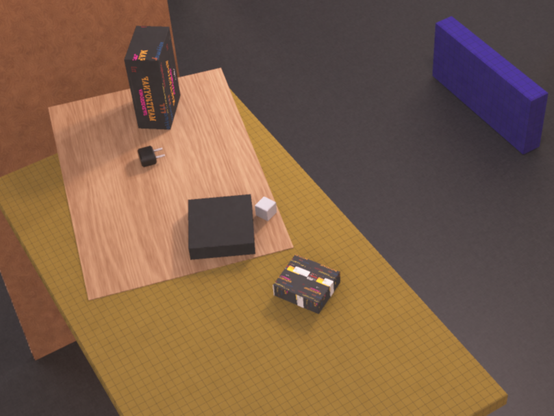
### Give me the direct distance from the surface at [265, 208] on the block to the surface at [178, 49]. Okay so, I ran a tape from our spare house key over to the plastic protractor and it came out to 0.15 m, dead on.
The direct distance between the surface at [265, 208] on the block and the surface at [178, 49] works out to 1.89 m.

